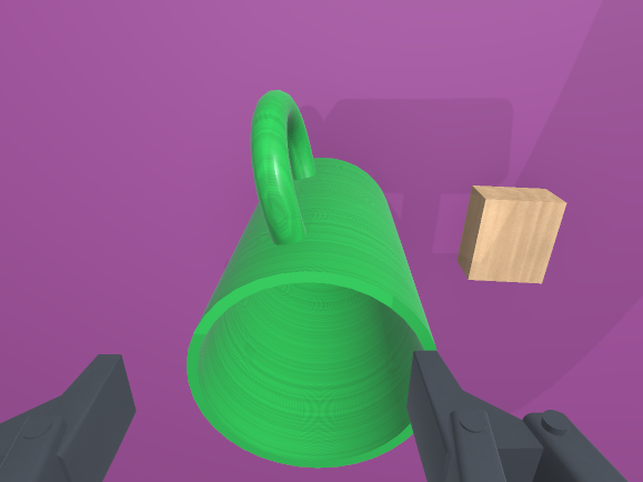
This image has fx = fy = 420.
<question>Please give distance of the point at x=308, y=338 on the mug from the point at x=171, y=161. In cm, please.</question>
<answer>10.7 centimetres</answer>
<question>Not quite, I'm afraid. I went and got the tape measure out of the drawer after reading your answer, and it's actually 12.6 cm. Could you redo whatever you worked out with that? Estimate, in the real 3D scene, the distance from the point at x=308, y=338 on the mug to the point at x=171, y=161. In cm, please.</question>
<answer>12.6 centimetres</answer>
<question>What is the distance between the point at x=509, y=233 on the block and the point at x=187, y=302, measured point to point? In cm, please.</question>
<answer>20.2 centimetres</answer>
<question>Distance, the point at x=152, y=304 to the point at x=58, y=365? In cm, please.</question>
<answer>9.7 centimetres</answer>
